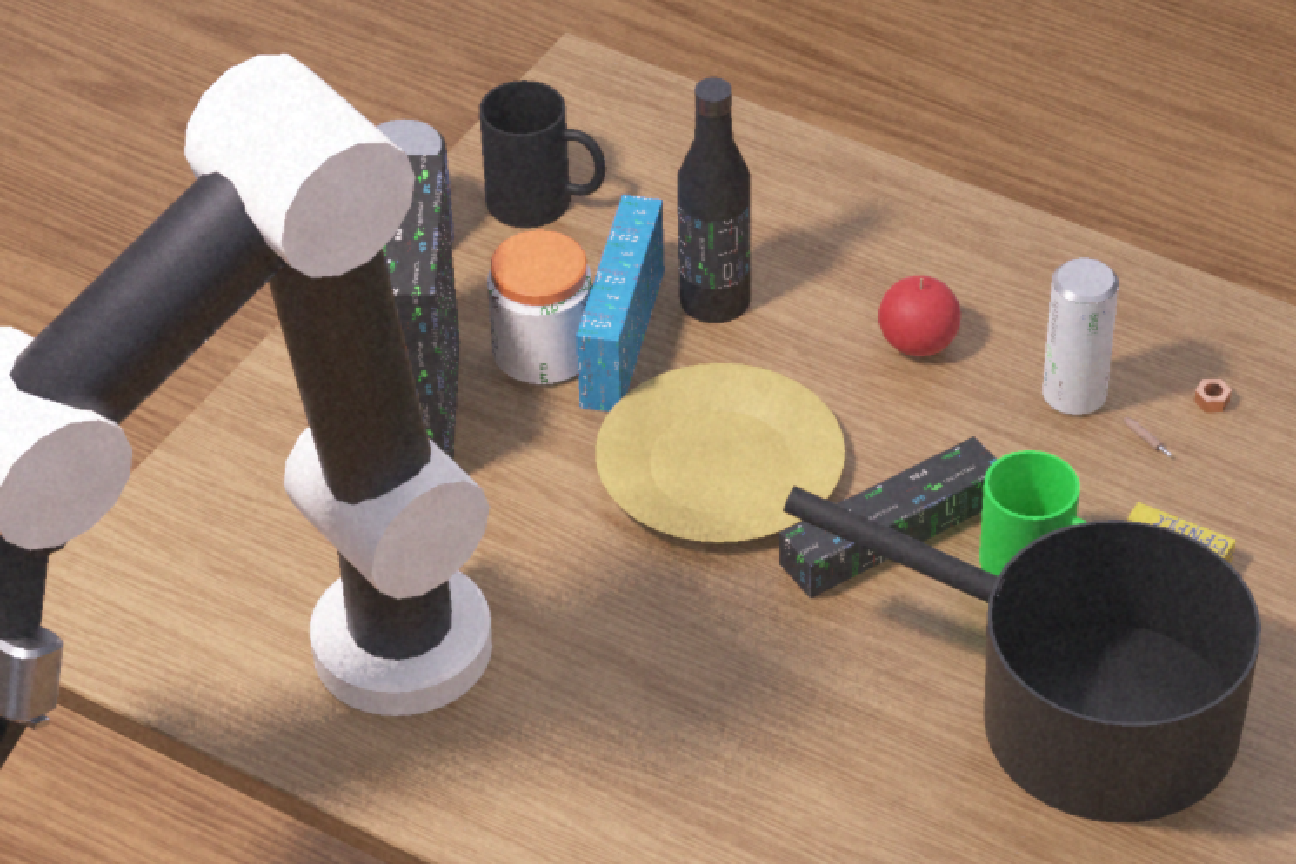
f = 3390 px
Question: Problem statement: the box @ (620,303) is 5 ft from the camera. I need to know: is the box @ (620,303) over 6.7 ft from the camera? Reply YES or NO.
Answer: NO

